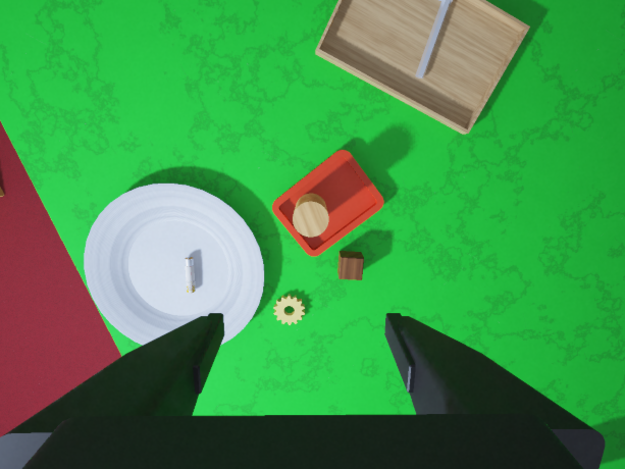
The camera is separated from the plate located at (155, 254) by 451 mm.
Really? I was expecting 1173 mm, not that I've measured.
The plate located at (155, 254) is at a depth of 451 mm.
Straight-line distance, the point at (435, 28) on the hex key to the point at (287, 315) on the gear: 370 mm.
